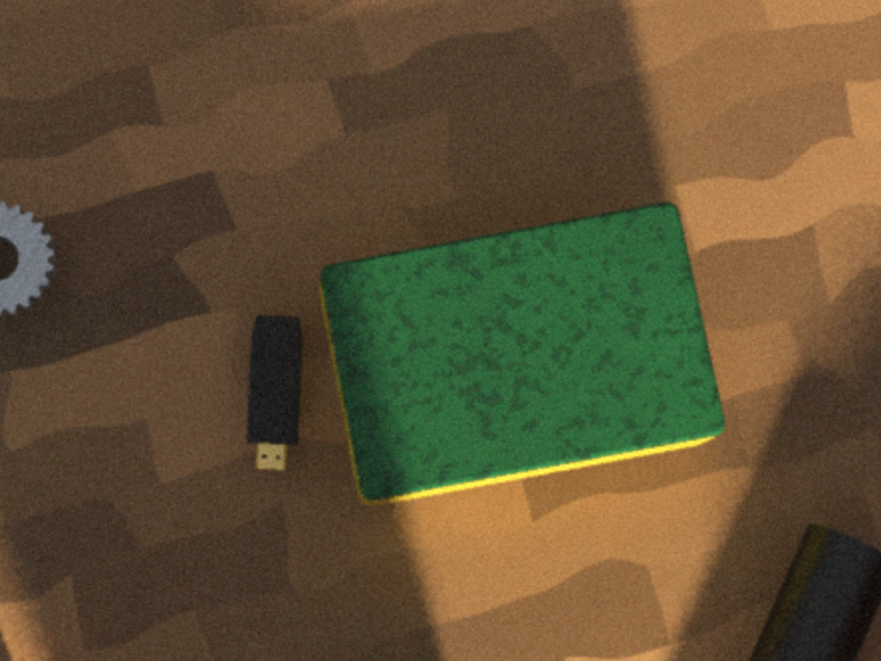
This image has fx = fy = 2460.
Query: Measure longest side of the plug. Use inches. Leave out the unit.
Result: 1.6
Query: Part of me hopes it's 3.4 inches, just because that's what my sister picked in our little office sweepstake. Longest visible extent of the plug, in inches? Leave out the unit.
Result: 1.6
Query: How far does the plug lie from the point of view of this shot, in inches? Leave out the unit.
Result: 25.8
